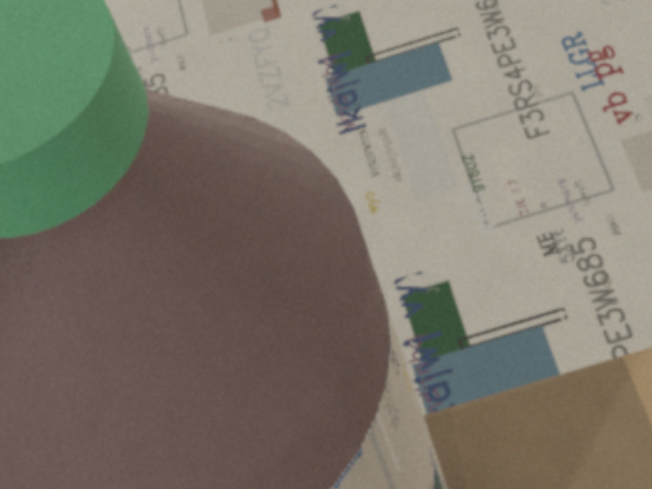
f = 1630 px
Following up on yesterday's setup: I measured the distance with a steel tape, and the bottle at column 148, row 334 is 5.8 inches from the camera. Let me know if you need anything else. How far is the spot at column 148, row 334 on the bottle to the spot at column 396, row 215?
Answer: Straight line: 34.4 inches.
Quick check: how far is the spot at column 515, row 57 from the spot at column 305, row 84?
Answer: 5.5 inches
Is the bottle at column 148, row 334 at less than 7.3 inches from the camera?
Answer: yes
